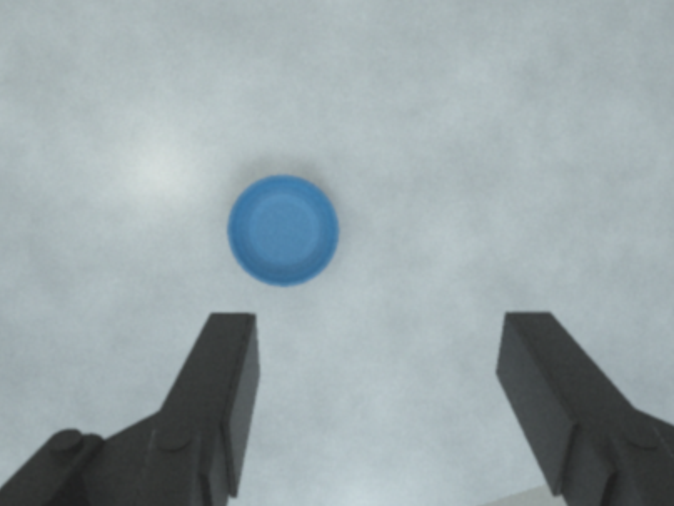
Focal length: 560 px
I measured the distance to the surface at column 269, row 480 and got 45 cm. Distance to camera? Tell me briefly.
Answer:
According to the information above, 45 cm.
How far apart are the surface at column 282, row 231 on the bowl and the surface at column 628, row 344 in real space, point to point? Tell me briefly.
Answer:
29.4 cm
